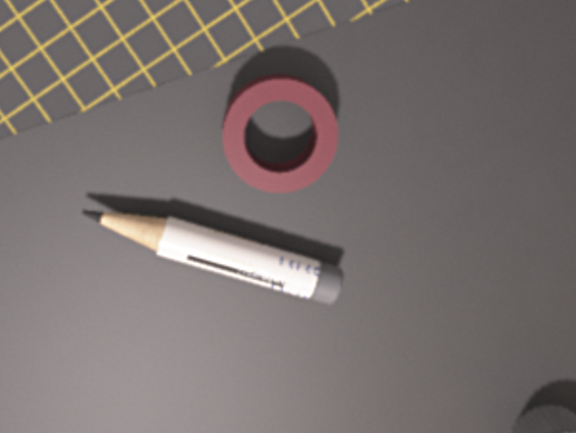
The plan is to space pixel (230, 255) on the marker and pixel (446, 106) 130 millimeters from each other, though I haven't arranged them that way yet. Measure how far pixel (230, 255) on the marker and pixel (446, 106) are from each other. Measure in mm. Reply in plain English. Between pixel (230, 255) on the marker and pixel (446, 106), the distance is 120 millimeters.
